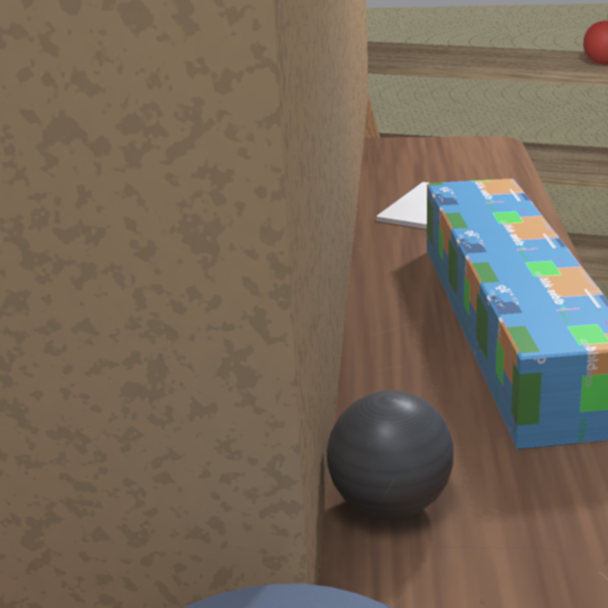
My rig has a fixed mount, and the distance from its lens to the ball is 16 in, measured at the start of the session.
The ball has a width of 2 in.
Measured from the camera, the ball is 16 in away.
